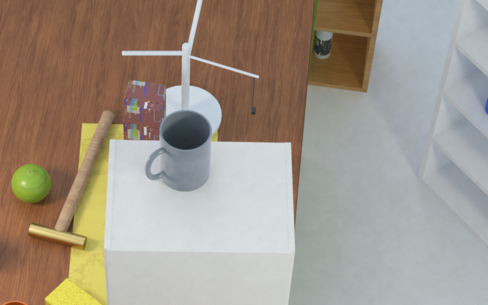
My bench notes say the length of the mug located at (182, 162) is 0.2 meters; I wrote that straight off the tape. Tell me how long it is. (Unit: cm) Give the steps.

Physical span = 20.0 cm, as given
Answer: 20.0 cm
